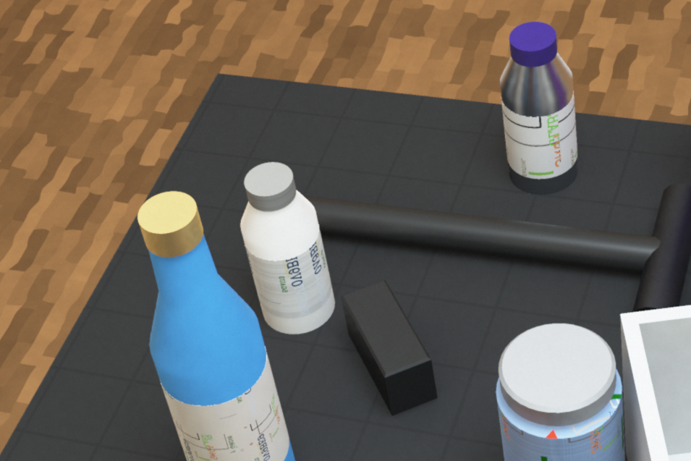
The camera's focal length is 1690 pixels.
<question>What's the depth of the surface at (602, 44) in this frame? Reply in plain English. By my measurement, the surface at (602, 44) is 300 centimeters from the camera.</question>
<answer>According to the information above, 300 centimeters.</answer>
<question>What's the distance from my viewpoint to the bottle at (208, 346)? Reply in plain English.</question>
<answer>The depth is 104.4 centimeters.</answer>
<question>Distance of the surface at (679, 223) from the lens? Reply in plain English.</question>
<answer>The camera is 127.2 centimeters from the surface at (679, 223).</answer>
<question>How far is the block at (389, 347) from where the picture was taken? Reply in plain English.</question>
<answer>It's 120.4 centimeters away.</answer>
